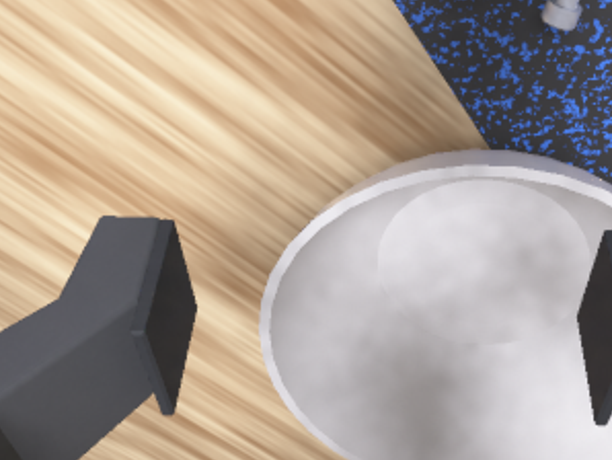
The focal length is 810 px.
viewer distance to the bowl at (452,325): 27 cm
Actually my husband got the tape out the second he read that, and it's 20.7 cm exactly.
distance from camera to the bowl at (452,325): 20.7 cm
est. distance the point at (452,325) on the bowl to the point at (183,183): 7.6 cm
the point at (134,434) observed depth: 26.3 cm
